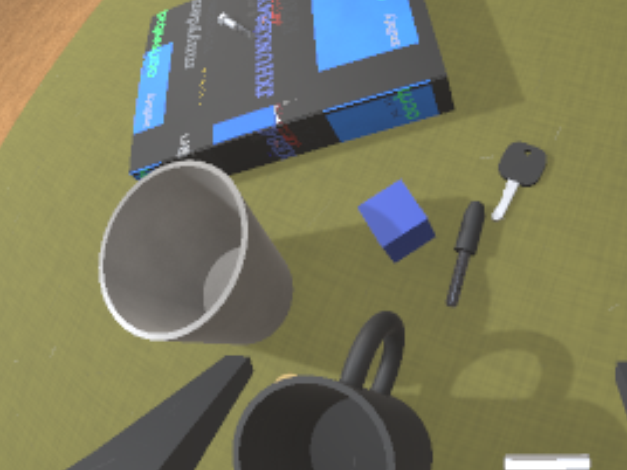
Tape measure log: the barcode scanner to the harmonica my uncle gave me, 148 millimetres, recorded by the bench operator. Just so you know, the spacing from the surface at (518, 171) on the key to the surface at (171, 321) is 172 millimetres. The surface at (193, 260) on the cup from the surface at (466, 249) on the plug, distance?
About 132 millimetres
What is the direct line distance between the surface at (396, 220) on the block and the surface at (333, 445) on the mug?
About 101 millimetres
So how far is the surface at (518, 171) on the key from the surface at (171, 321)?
172 millimetres
